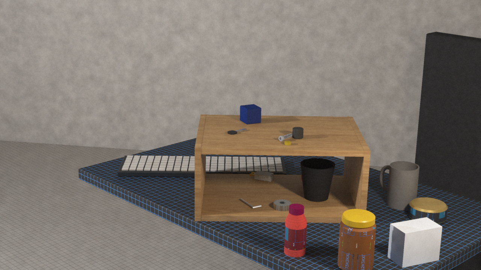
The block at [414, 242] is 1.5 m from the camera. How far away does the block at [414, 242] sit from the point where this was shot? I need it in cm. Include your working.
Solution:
Distance ≈ 150.0 cm (as stated)
So the depth is 150.0 cm.
